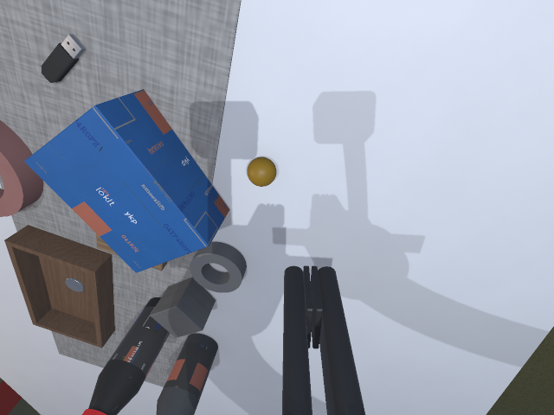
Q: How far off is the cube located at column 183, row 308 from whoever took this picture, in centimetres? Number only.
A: 31.3
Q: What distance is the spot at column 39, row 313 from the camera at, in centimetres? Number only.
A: 41.1
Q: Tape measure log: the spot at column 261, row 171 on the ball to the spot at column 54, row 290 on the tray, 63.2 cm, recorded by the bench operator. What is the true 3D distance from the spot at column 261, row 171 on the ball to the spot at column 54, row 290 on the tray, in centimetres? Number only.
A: 63.2
